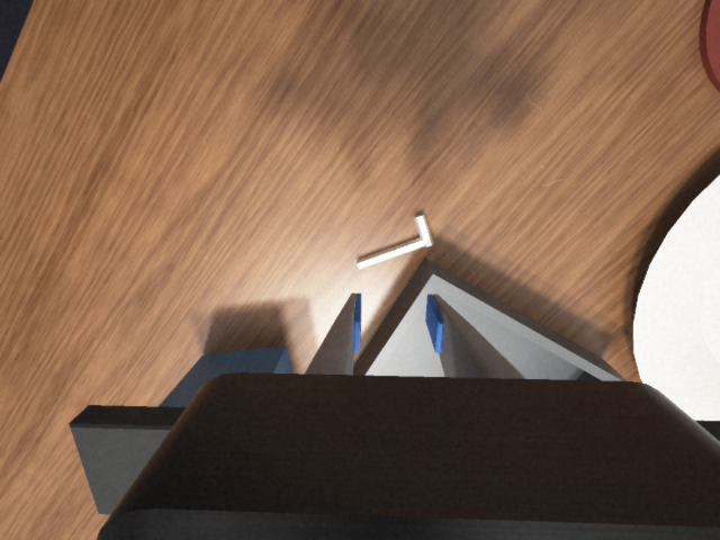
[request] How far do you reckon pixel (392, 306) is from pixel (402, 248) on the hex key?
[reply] 4.1 cm.
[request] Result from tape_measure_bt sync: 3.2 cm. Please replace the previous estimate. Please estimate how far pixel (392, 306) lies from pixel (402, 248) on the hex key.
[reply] 3.2 cm.
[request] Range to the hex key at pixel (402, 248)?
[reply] 16.5 cm.
